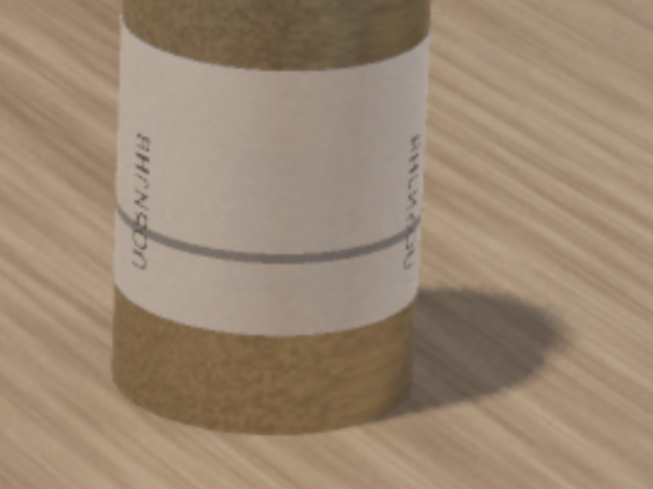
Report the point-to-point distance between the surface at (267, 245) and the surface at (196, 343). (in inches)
0.7 inches.

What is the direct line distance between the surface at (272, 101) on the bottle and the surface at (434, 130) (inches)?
5.5 inches.

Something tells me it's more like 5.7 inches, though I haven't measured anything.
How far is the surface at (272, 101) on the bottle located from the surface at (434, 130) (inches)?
5.5 inches.

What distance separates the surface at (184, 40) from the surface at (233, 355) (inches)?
1.8 inches.

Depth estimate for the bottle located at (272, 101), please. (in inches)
31.5 inches.

